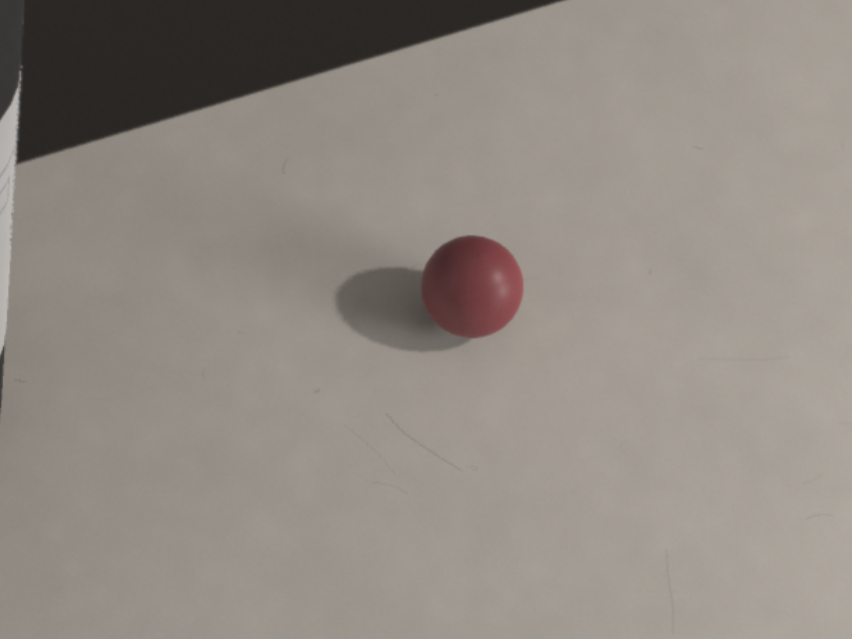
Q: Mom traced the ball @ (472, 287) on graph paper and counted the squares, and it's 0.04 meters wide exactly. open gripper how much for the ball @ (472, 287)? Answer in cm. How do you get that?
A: Actual size = 4.0 cm, as given
There's nothing to calculate: the width is 4.0 cm.
